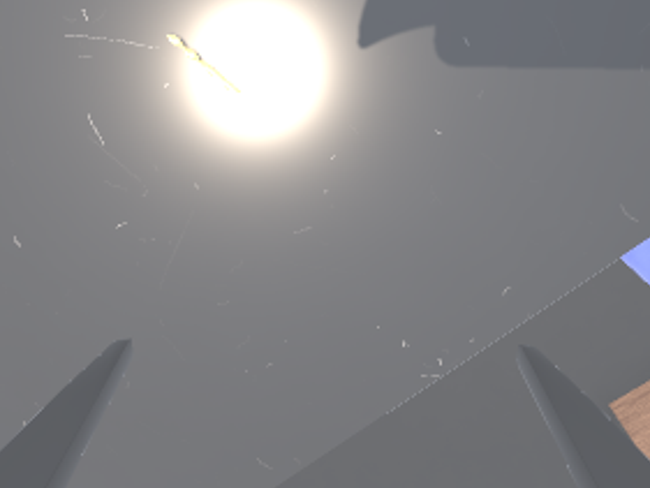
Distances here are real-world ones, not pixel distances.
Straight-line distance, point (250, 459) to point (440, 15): 41.9 cm.
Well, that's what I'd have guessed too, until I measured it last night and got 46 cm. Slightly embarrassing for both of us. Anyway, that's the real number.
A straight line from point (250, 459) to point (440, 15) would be 46 cm long.
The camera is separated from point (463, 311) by 45.2 cm.
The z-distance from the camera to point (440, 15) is 33.2 cm.
